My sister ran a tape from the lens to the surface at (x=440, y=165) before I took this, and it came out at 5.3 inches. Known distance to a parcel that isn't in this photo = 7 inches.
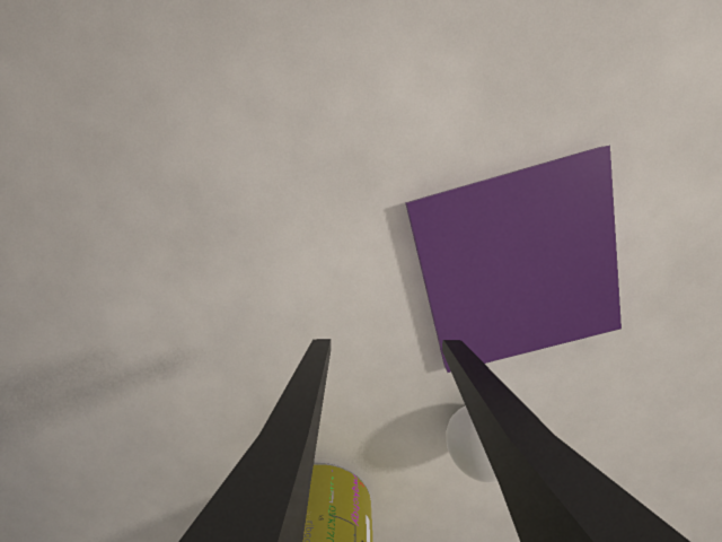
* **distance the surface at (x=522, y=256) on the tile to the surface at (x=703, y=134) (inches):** 3.5
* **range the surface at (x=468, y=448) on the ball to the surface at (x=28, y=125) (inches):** 9
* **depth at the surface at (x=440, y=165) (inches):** 5.3
